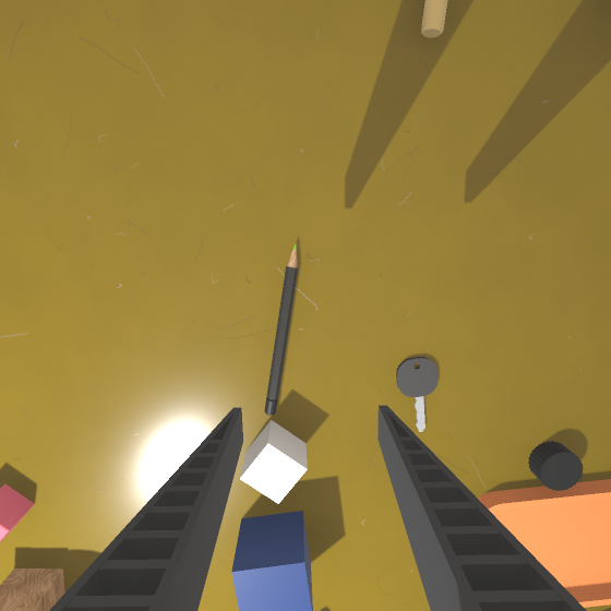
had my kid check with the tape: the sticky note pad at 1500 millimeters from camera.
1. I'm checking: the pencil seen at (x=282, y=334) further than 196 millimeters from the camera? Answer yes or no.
yes
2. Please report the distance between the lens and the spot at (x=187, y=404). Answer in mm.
259 millimeters
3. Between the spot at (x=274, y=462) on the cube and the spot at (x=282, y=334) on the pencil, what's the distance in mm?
77 millimeters
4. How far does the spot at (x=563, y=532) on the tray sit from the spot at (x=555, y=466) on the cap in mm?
65 millimeters
